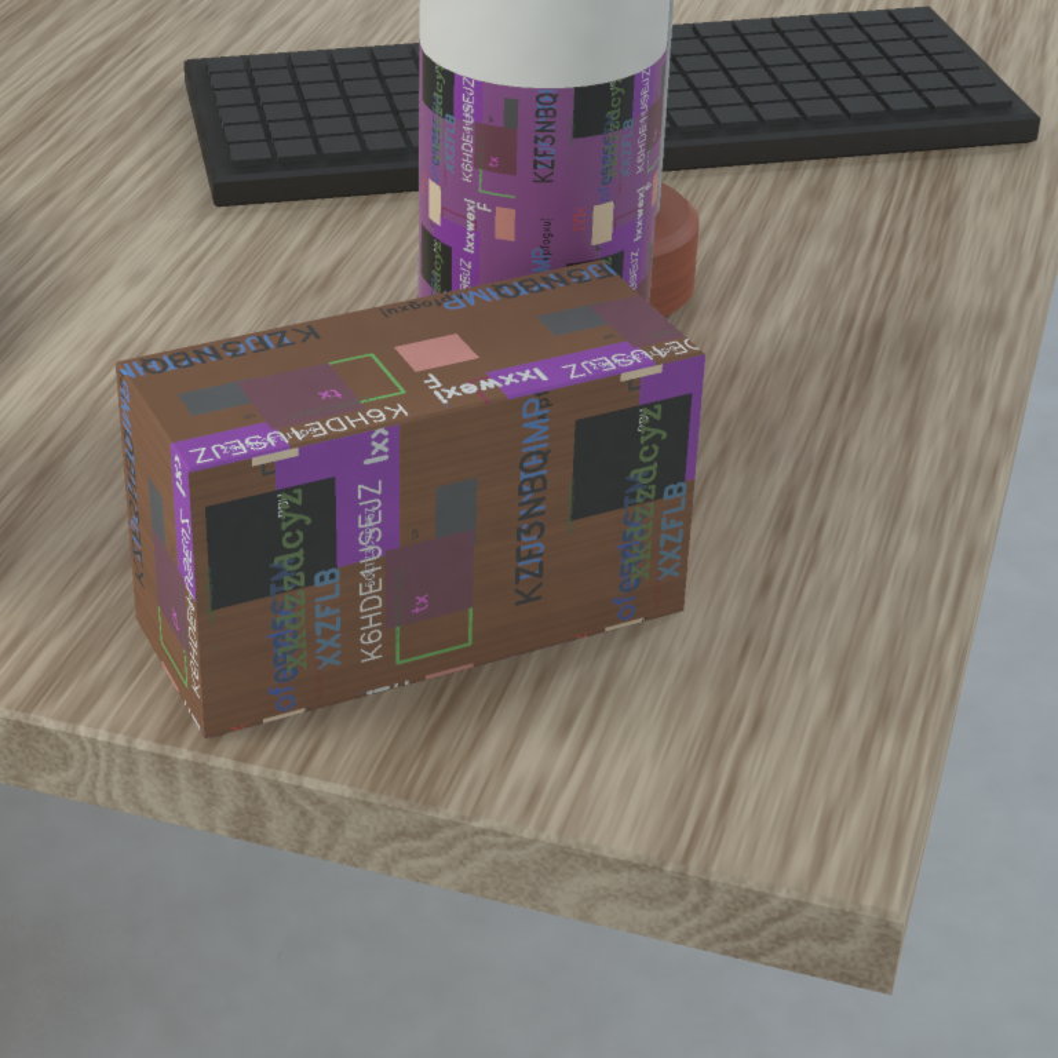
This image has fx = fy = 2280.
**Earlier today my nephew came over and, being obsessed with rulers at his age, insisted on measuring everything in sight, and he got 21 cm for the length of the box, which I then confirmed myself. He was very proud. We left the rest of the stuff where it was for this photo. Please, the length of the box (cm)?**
21 cm

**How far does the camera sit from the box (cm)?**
78 cm

